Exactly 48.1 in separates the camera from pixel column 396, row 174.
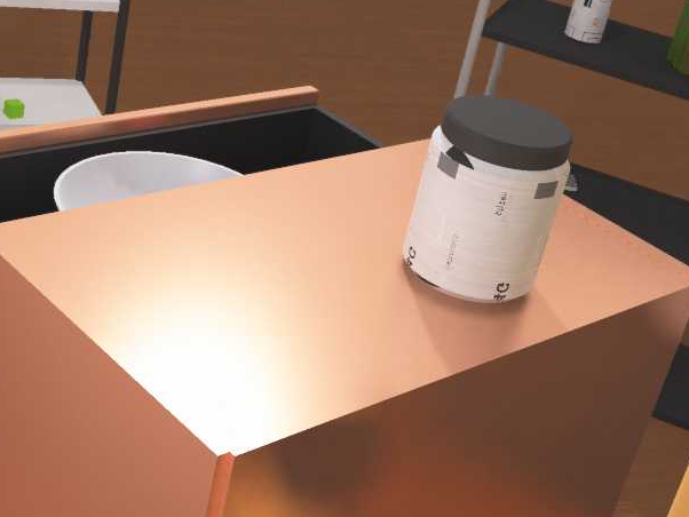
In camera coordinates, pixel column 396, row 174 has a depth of 48.1 in.
